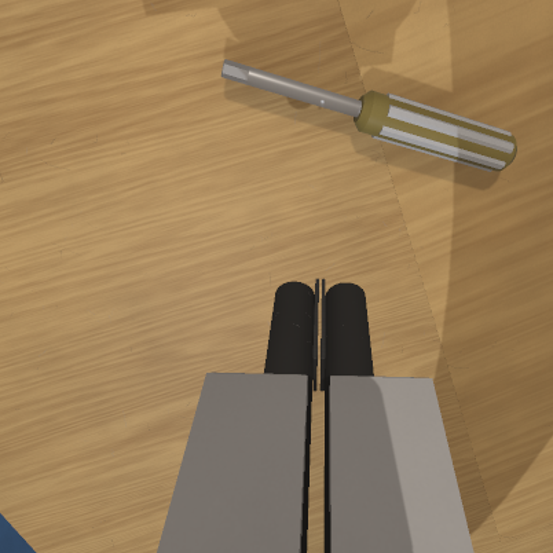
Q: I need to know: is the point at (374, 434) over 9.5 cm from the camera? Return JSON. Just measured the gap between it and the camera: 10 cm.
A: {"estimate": true}
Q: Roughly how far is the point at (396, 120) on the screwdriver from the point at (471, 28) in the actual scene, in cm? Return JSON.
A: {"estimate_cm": 6.2}
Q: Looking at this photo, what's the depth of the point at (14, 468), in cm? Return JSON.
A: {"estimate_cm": 30.8}
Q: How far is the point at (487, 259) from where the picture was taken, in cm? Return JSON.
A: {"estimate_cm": 26.3}
